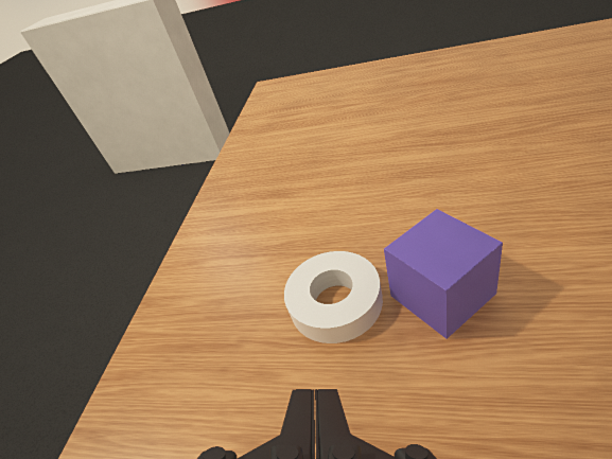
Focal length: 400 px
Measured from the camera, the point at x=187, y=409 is 27 cm away.
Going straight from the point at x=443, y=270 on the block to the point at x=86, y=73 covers 181 cm.
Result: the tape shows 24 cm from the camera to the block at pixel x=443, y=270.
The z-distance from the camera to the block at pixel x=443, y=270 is 24 cm.
